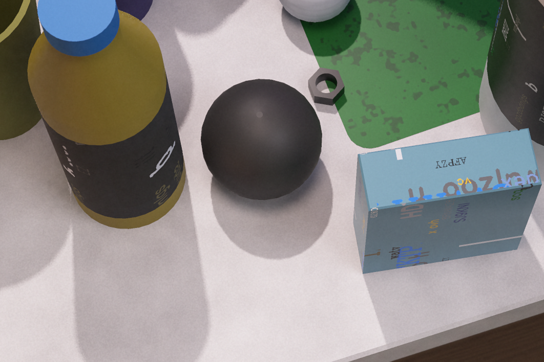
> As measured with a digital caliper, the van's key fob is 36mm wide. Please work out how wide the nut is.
18mm
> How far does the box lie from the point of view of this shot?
646mm
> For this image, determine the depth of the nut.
759mm
